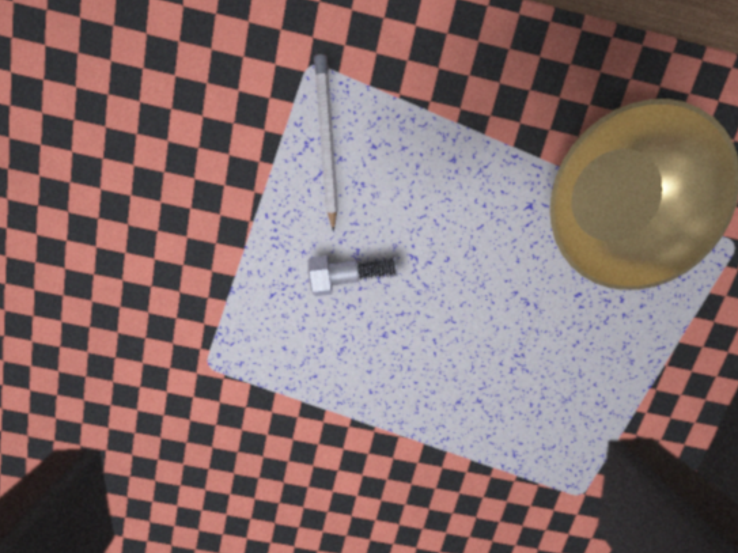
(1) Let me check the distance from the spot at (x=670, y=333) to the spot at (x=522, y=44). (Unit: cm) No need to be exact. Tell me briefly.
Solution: Roughly 24cm in a straight line.
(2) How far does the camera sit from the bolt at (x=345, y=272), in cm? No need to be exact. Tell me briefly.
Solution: 31cm, roughly.
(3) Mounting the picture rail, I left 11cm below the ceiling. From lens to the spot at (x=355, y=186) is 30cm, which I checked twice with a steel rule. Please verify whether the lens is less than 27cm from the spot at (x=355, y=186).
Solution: no
